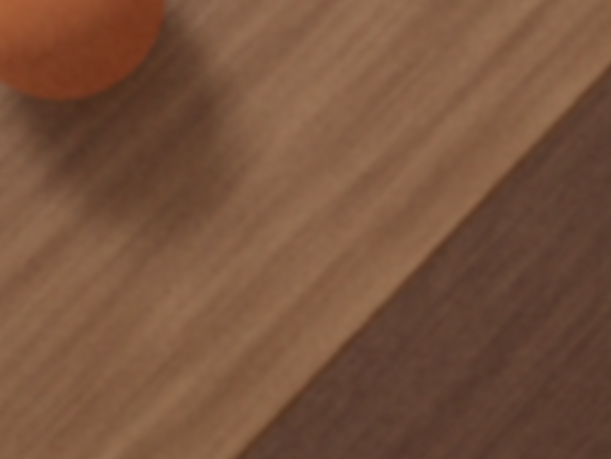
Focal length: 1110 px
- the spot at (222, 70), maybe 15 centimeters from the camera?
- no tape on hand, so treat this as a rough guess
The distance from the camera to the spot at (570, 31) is 23.4 centimeters.
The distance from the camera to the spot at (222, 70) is 22.6 centimeters.
